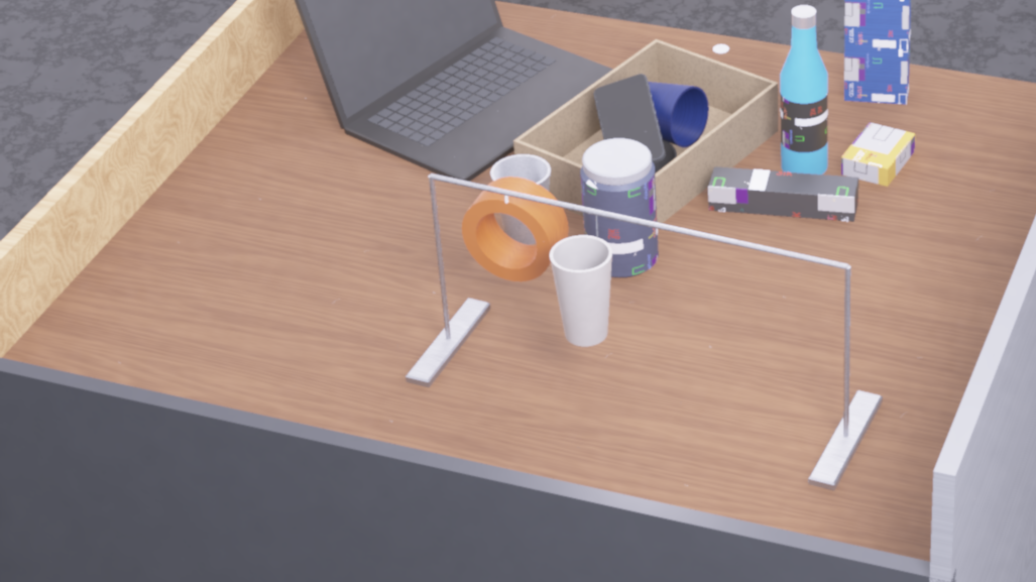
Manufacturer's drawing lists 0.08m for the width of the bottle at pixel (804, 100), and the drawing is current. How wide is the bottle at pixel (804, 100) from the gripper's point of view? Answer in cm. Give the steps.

True size ≈ 8.0 cm (as stated)
So the width is 8.0 cm.
